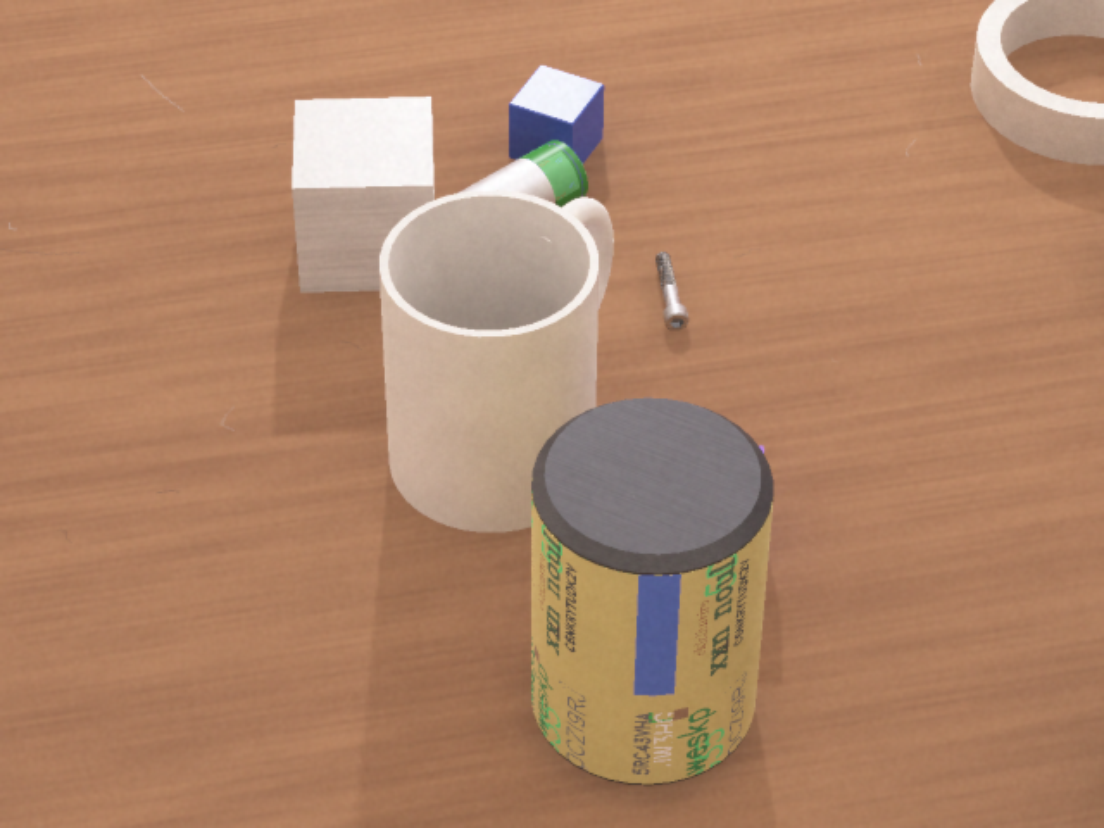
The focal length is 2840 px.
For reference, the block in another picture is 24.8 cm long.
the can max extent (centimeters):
12.6
